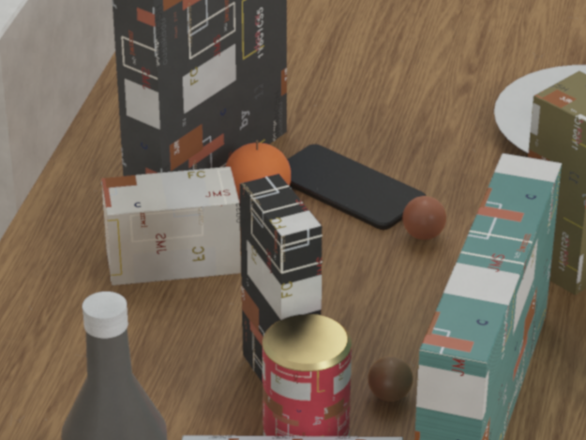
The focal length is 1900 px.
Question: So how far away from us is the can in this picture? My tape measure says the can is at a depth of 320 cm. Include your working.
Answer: Distance ≈ 320.0 cm (your figure)
Answer: 320.0 cm
